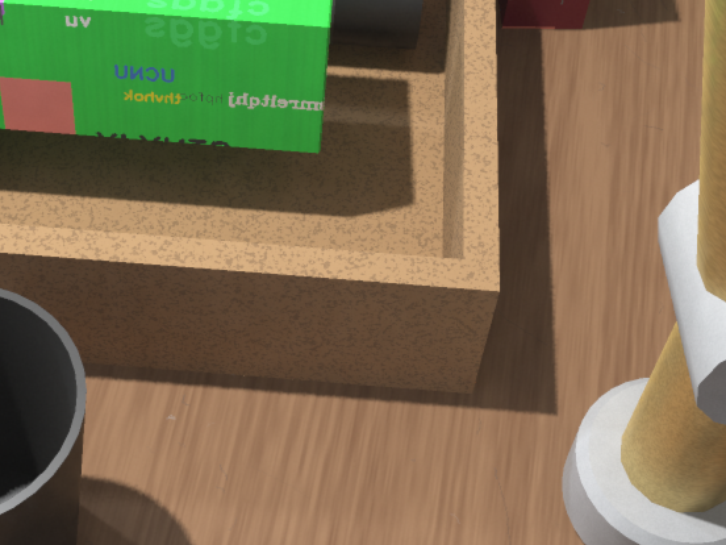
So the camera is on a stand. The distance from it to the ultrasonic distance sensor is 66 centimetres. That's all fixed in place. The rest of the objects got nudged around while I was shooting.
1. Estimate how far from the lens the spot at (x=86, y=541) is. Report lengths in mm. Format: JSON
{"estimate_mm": 522}
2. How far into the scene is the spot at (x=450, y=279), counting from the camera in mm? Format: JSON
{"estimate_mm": 513}
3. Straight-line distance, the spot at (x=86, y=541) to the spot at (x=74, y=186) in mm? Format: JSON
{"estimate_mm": 172}
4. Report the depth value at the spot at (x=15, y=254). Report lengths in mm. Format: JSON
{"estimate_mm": 507}
